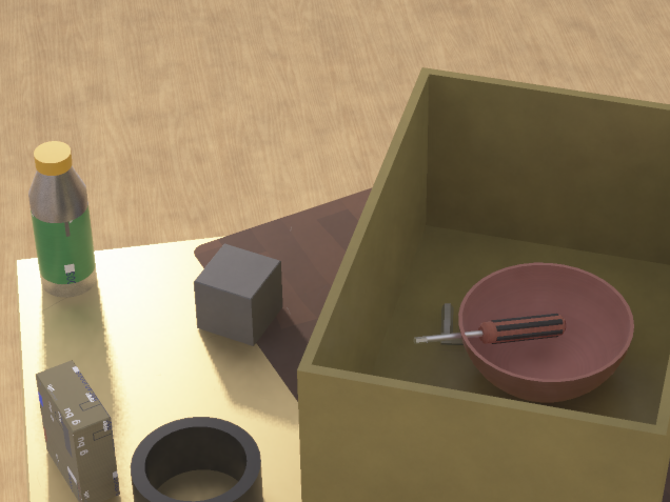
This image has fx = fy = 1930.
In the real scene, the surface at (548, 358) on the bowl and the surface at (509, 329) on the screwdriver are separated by 0.05 meters, point to point.
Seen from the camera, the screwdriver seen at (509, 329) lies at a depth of 1.56 meters.
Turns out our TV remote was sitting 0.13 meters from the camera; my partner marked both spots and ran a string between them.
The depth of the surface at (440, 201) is 1.71 meters.
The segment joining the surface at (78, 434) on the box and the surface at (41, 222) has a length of 0.25 meters.
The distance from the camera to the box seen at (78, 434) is 1.44 meters.
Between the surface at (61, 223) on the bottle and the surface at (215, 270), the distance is 0.13 meters.
